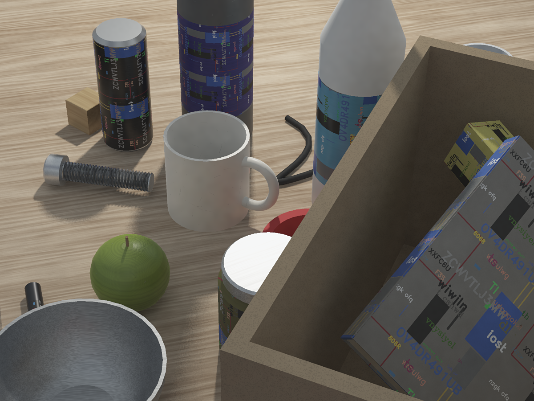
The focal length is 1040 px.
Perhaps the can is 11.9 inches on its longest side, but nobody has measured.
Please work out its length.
5.5 inches
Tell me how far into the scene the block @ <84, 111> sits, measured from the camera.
43.2 inches
